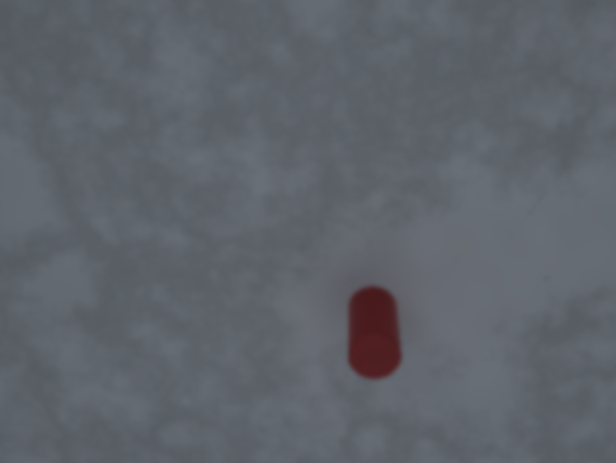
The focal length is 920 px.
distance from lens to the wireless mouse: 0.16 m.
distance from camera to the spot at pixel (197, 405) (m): 0.403
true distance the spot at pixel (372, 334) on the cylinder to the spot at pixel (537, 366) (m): 0.09
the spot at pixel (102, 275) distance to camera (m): 0.379
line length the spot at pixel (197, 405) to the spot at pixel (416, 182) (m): 0.139
